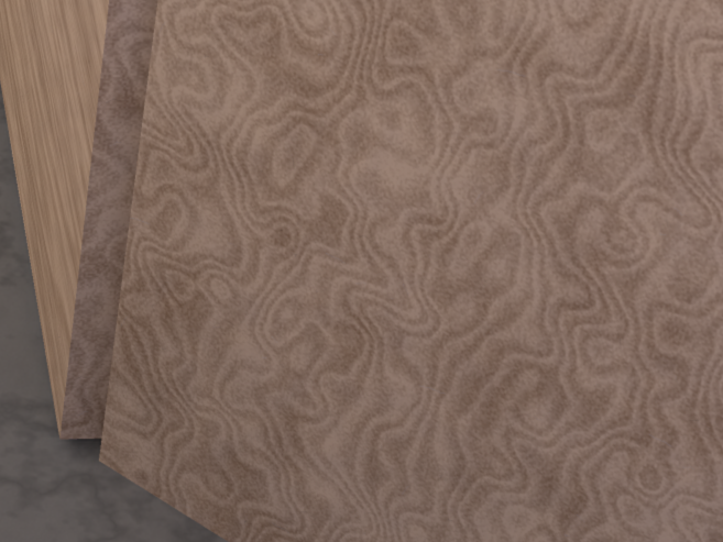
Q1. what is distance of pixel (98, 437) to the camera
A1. approx. 59 cm

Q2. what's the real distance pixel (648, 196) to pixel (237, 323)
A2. approx. 12.6 cm

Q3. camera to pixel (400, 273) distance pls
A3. approx. 49.7 cm

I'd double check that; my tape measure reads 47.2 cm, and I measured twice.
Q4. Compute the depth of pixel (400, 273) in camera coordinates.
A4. 47.2 cm

